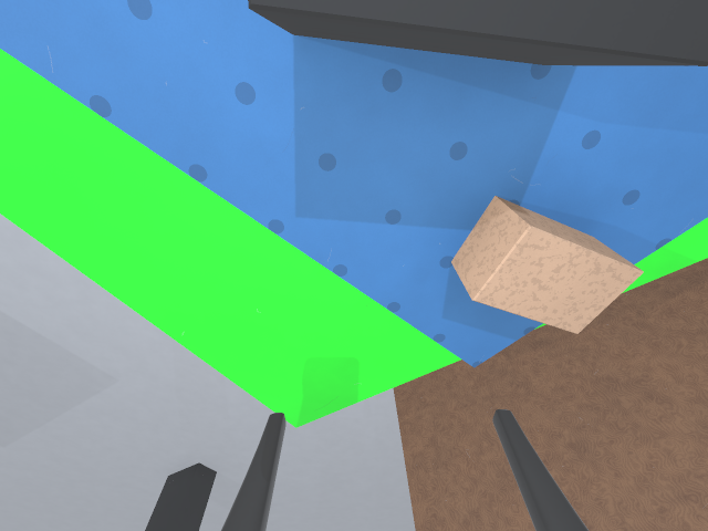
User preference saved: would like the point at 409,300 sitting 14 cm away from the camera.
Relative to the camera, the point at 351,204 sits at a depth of 17.5 cm.
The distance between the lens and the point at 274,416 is 10.6 cm.
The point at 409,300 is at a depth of 21.4 cm.
